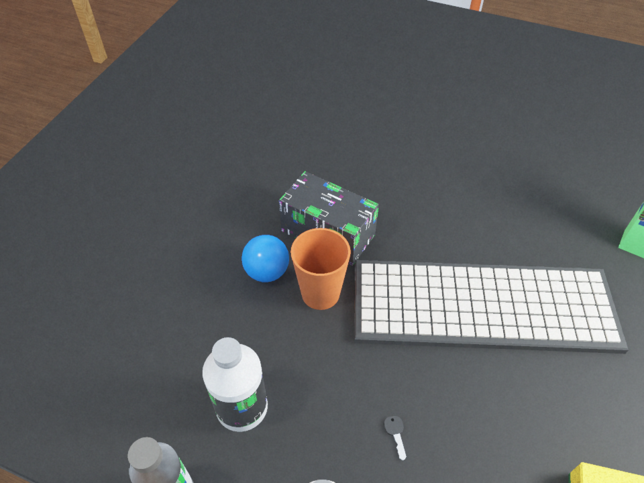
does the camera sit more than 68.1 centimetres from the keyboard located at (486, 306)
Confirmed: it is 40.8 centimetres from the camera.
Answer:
nope
